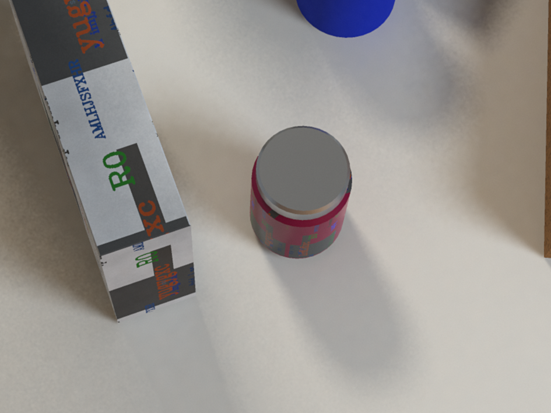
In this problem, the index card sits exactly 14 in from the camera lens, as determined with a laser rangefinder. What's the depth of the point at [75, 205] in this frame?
41.2 in
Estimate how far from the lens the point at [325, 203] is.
37.3 in
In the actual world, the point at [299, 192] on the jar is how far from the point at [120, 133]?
5.1 in
